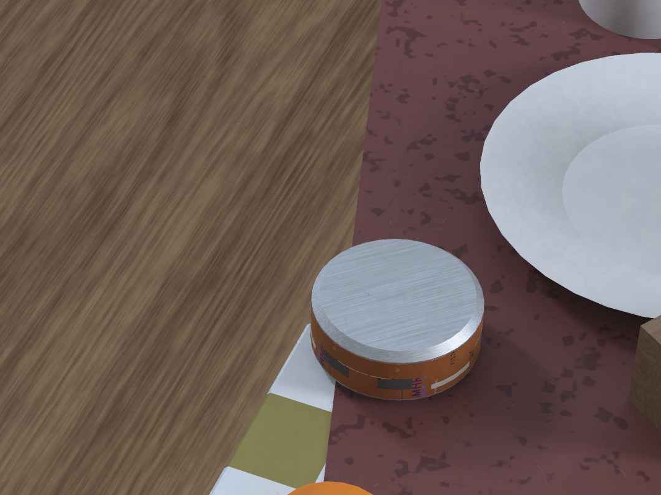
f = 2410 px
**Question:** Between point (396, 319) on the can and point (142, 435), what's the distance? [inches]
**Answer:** roughly 44.8 inches

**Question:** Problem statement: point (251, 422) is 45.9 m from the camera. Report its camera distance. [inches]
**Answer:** I think there's been a mix-up: it looks like 45.9 inches, not 45.9 m.

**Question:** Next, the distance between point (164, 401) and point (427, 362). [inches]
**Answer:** roughly 46.2 inches

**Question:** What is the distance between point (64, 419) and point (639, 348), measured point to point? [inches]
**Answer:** Somewhere around 47.6 inches.

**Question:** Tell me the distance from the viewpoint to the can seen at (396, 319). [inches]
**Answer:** That's 45.9 inches.

